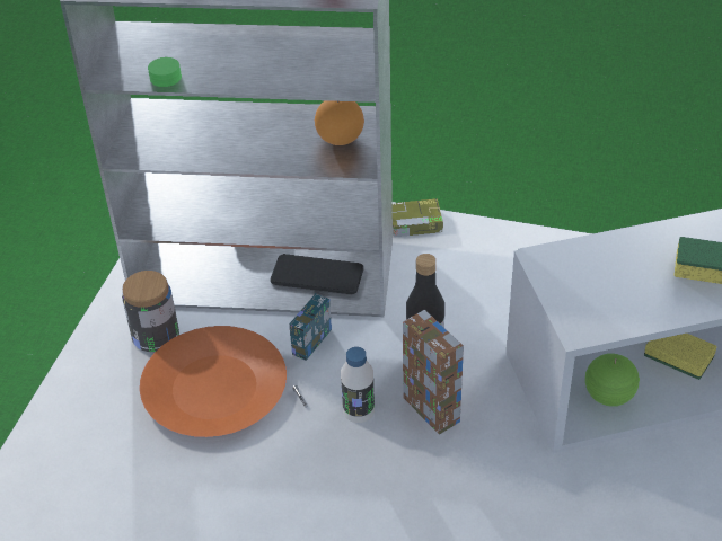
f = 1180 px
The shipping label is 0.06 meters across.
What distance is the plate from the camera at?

roughly 1.89 meters

